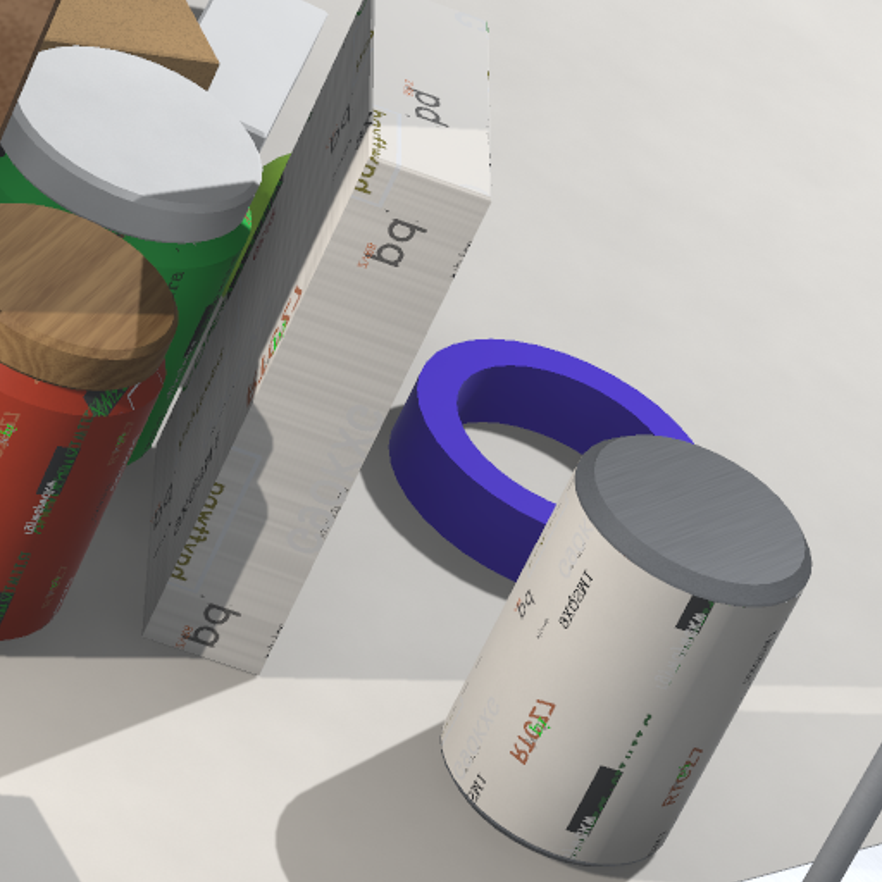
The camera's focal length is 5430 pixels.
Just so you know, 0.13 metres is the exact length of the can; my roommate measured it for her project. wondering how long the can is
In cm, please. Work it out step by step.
Actual span = 13.0 cm, as given
So the length is 13.0 cm.
